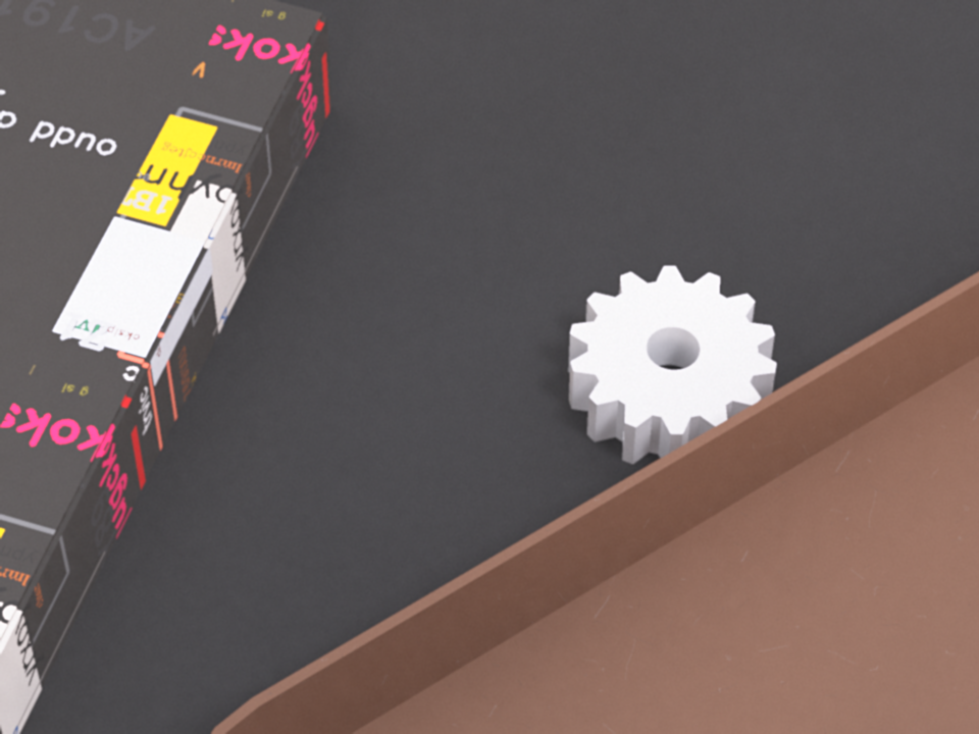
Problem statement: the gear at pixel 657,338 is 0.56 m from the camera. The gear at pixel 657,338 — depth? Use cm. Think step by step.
Depth ≈ 56.0 cm (as stated)
There's nothing to calculate: the depth is 56.0 cm.
